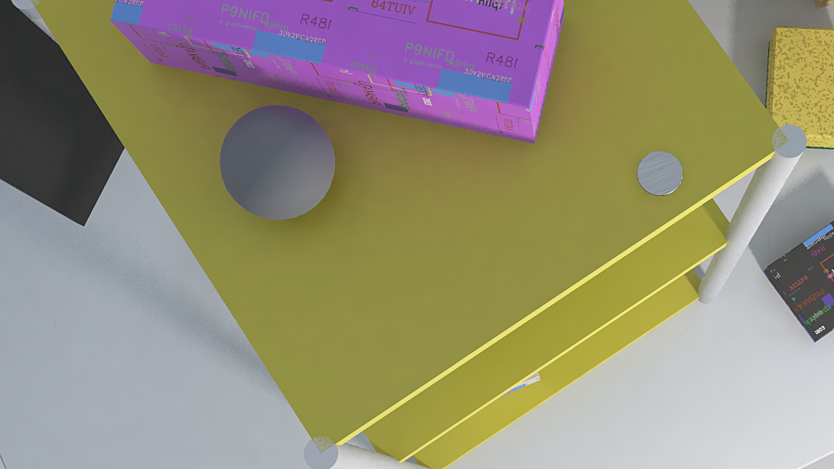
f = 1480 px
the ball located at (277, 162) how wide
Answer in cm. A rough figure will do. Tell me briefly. That'd be about 6 cm.
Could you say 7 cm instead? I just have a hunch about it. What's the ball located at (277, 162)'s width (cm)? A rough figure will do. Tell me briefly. Maybe 6 cm.
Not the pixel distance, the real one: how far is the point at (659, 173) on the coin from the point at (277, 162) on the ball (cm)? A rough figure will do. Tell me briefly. approx 19 cm
